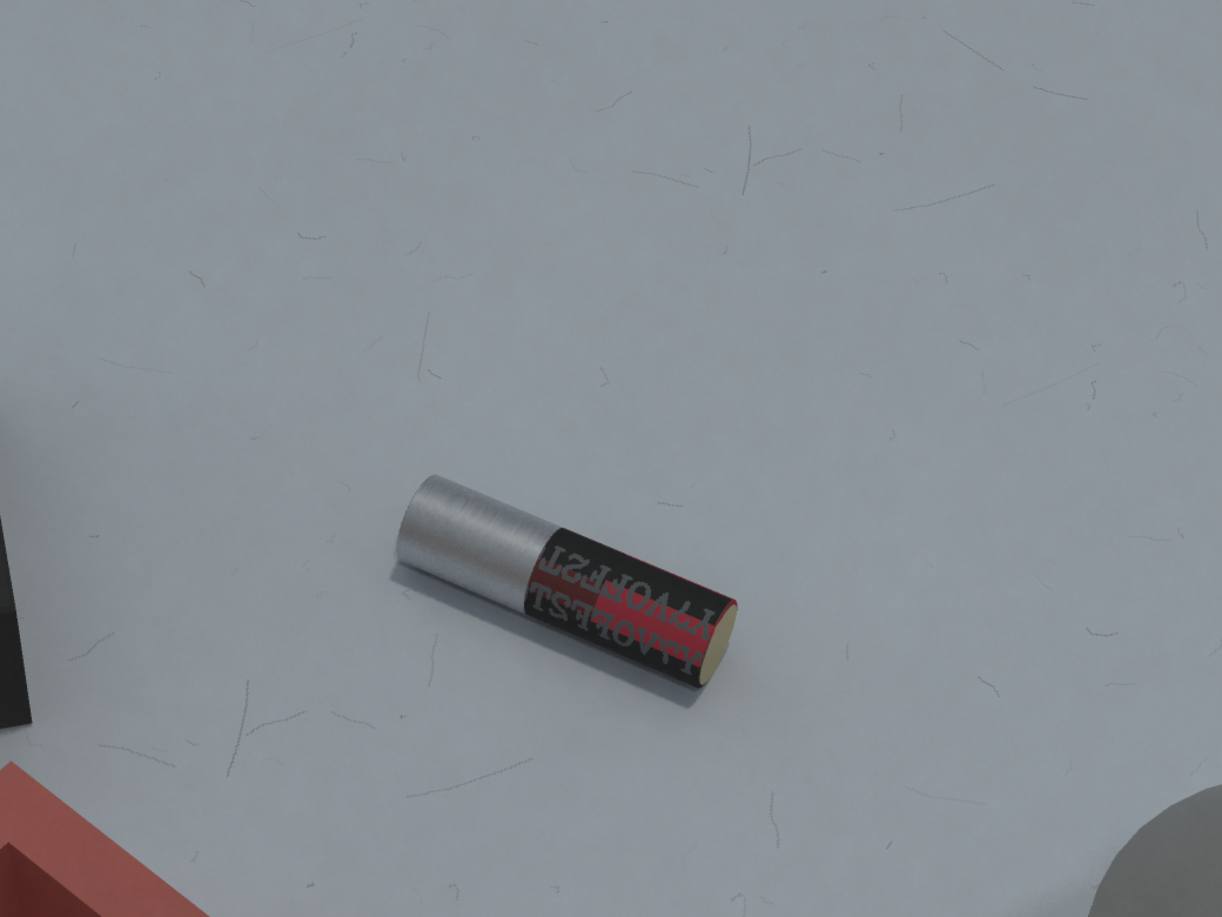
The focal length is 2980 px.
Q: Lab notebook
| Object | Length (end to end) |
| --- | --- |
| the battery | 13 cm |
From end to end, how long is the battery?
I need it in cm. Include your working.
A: True size = 13.0 cm (given)
So the length is 13.0 cm.
